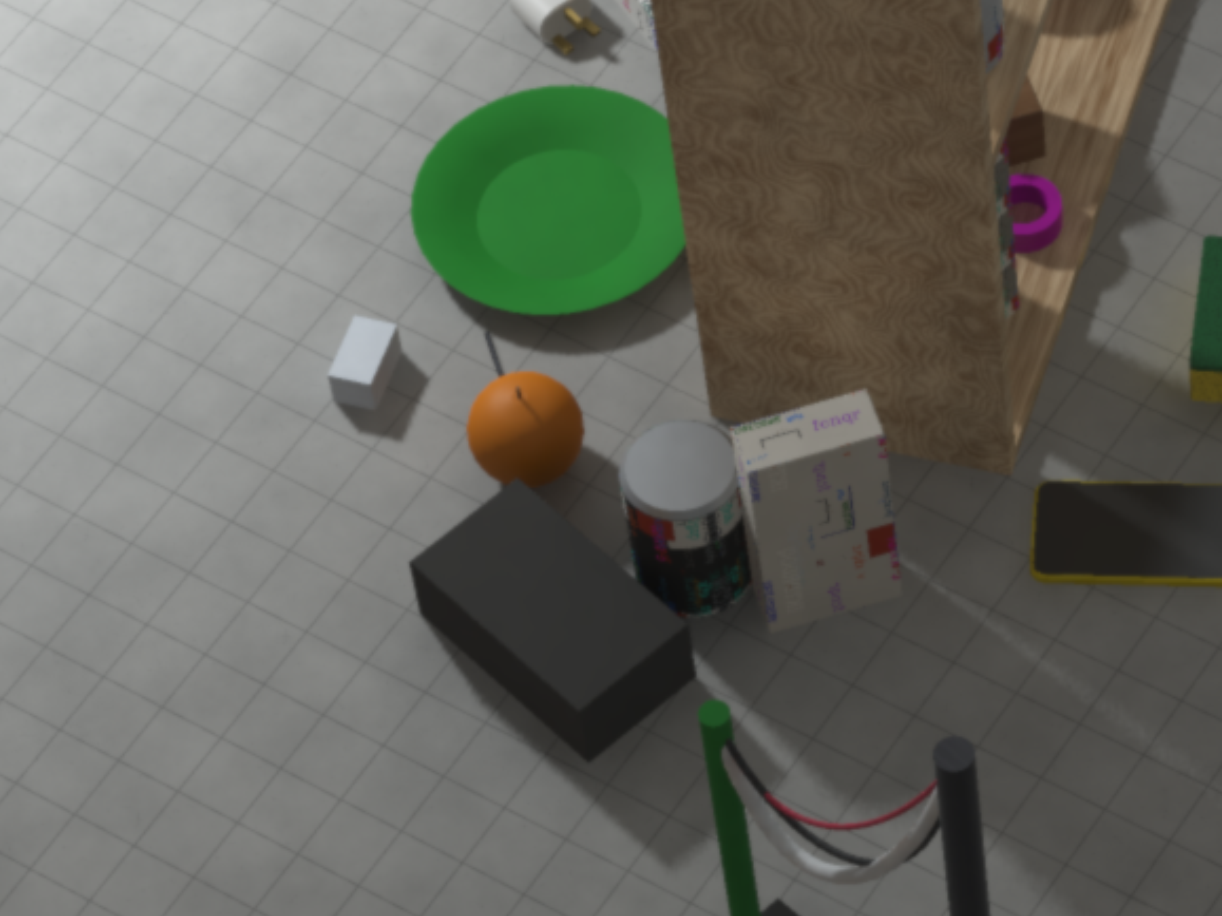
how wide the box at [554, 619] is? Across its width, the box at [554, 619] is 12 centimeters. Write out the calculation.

True span = 12.0 cm (as stated)
There's nothing to calculate: the width is 12.0 cm.
